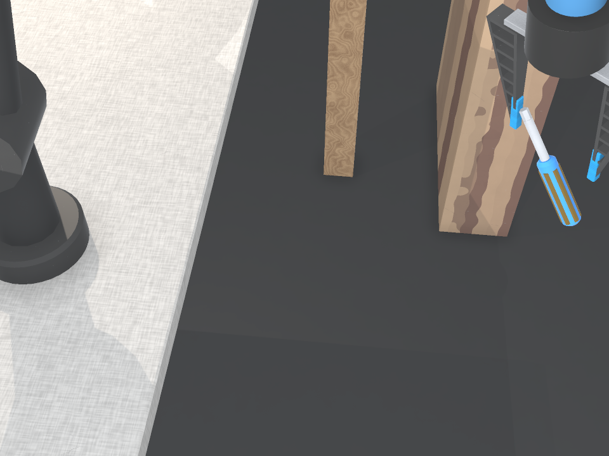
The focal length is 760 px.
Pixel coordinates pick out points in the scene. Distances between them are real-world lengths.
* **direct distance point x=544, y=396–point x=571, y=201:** 100.8 centimetres
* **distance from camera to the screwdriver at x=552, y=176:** 68.8 centimetres
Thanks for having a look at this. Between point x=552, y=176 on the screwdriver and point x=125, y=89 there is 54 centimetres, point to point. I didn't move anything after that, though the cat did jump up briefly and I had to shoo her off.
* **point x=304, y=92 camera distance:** 229.5 centimetres
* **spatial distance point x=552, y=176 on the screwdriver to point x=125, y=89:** 54 centimetres
